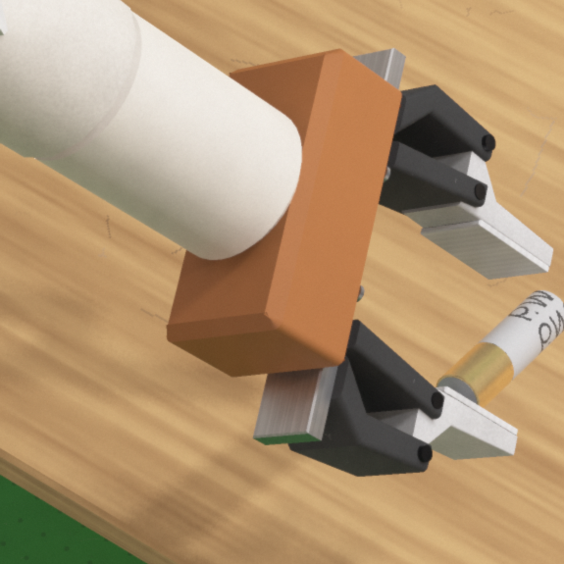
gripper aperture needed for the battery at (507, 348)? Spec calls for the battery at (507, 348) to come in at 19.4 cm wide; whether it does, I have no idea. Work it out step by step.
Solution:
Distance ≈ 75.2 cm
Opposite edges: (488, 332), (522, 369)
Apparent size = √((522 − 488)² + (369 − 332)²) = 50 px
Focal length ≈ 2690 px
Real size = distance × apparent size ÷ focal length = 75.2 × 50 ÷ 2690 = 1.4 cm
